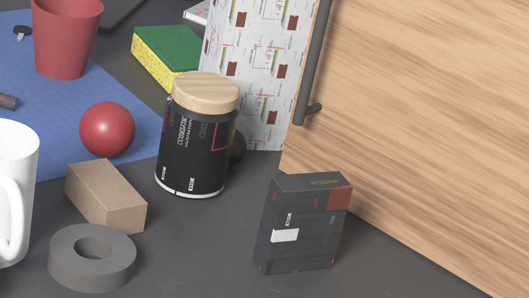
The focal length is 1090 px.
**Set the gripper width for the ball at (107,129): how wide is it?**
Maybe 0.053 m.

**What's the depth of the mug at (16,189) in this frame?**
Its depth is about 0.823 m.

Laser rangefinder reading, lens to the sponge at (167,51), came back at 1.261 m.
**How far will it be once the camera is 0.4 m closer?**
It works out to 0.861 m.

